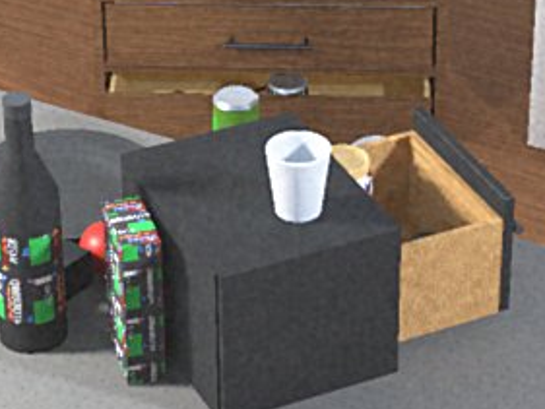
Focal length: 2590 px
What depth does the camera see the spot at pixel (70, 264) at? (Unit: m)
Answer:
2.89m
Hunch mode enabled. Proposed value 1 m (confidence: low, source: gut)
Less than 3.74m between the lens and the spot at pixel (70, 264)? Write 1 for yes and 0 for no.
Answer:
1
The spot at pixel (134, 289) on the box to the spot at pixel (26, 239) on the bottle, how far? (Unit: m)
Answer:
0.13m
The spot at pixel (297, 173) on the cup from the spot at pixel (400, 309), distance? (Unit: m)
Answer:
0.22m
